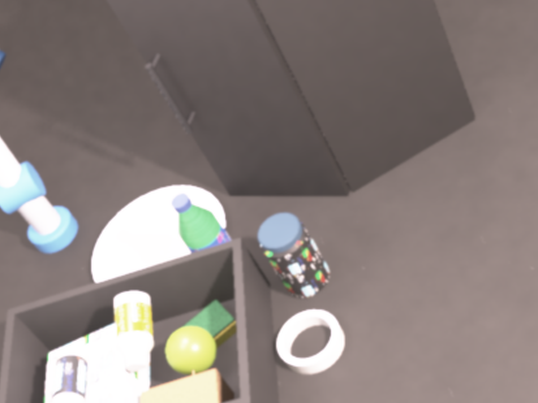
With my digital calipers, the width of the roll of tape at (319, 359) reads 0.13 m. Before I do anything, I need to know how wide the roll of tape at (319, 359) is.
0.13 m

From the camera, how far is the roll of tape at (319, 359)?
2.29 m

